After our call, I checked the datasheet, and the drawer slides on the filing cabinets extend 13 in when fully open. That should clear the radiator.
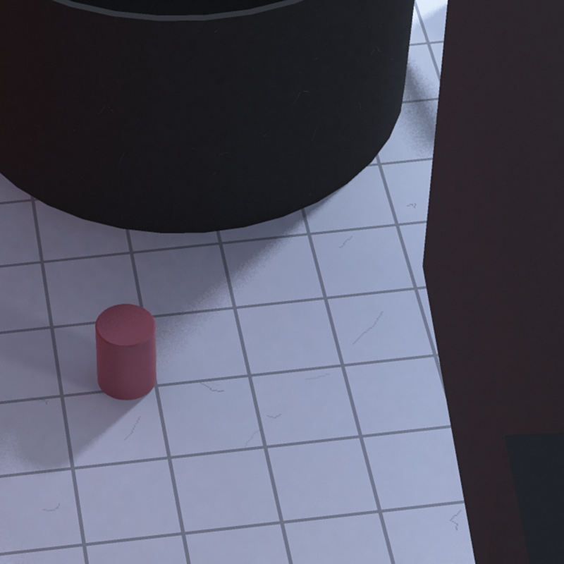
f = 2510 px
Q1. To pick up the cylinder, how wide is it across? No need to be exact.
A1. 1 in

